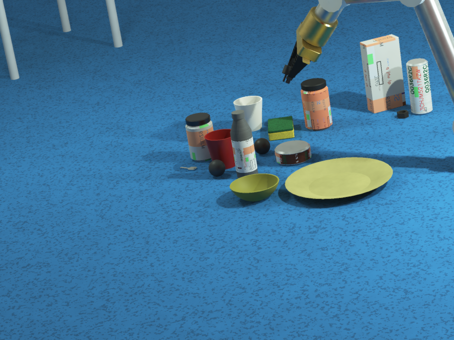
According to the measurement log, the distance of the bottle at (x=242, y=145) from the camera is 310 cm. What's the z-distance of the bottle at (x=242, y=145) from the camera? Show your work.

Depth = 310.0 cm (from the question)
There's nothing to calculate: the depth is 310.0 cm.
